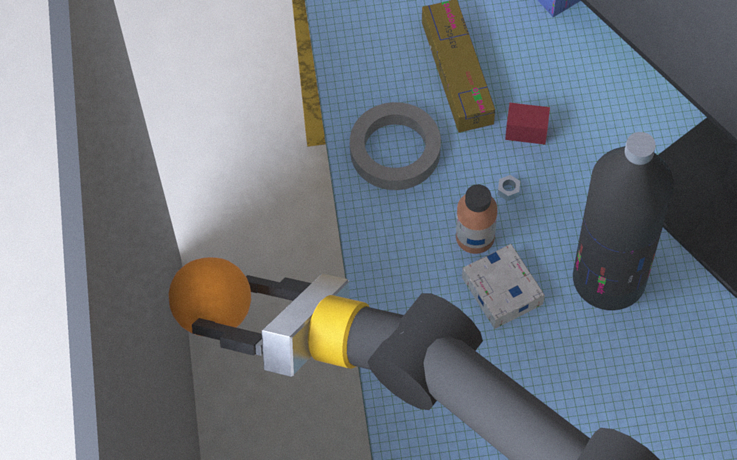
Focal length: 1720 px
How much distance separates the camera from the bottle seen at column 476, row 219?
About 6.6 ft
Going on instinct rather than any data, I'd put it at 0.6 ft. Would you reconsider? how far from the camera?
About 6.6 ft
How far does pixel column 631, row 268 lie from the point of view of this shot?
About 6.3 ft
